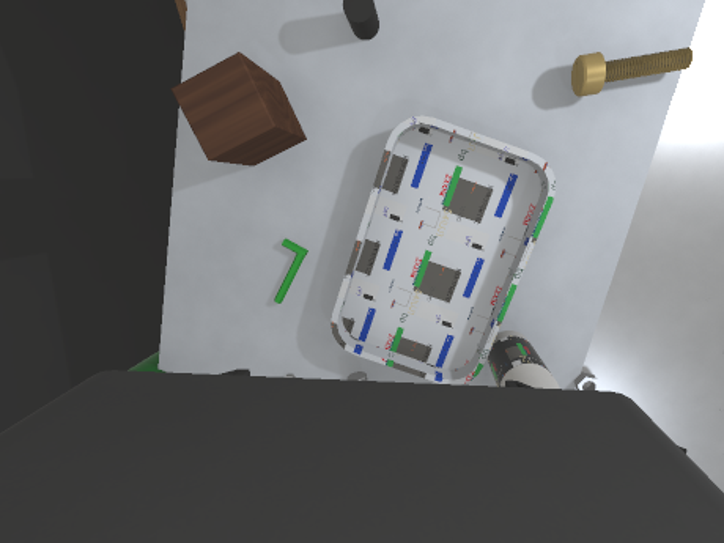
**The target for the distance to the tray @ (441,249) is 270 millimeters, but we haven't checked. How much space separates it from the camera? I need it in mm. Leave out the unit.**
358

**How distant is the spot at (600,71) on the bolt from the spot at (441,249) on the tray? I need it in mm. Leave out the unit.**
186

